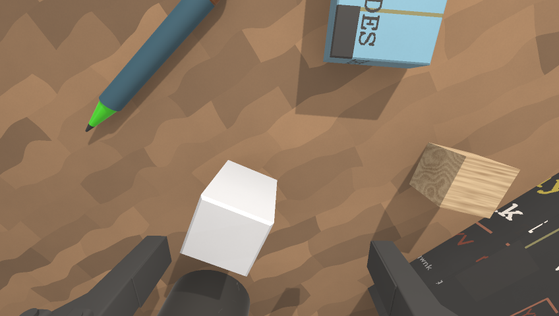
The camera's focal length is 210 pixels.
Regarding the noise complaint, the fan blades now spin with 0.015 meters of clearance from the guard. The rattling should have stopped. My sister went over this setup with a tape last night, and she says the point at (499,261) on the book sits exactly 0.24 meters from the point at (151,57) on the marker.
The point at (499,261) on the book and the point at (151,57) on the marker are 0.24 meters apart.
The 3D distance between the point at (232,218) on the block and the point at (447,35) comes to 0.15 meters.
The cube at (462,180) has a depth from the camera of 0.11 meters.
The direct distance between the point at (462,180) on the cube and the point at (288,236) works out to 0.11 meters.
